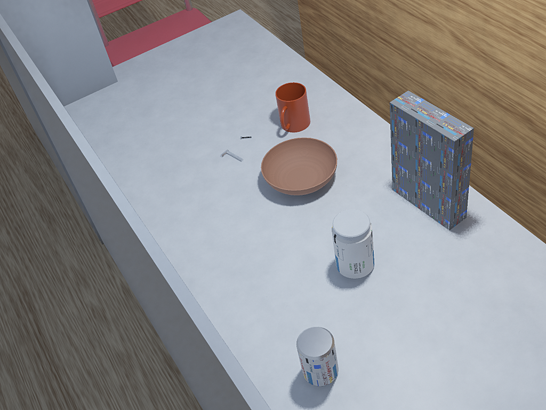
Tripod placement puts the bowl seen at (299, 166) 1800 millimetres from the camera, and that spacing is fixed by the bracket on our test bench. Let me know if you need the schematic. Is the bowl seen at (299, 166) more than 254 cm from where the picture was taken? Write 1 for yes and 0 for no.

0

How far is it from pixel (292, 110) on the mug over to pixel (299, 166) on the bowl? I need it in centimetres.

As the crow flies, pixel (292, 110) on the mug to pixel (299, 166) on the bowl is 16 cm.

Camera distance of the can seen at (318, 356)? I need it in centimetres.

The can seen at (318, 356) sits 128 cm from the camera.

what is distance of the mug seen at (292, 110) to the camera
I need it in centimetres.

In camera coordinates, the mug seen at (292, 110) has a depth of 185 cm.

